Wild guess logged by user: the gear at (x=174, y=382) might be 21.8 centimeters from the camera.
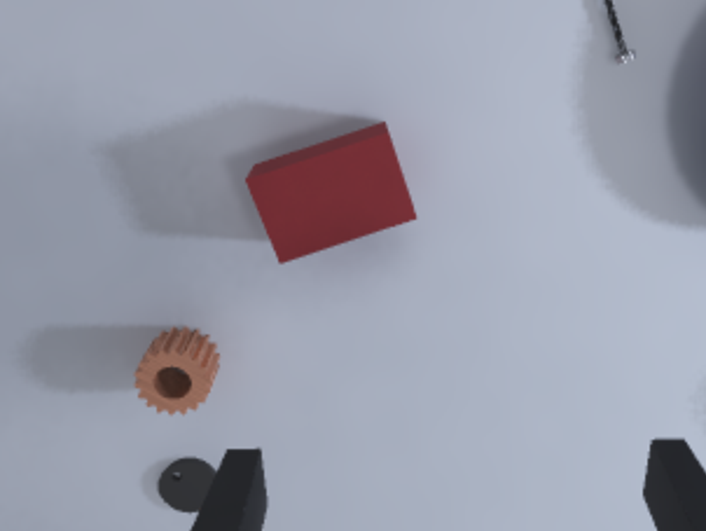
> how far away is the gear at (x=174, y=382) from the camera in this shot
About 28.8 centimeters.
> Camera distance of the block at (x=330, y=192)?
About 24.6 centimeters.
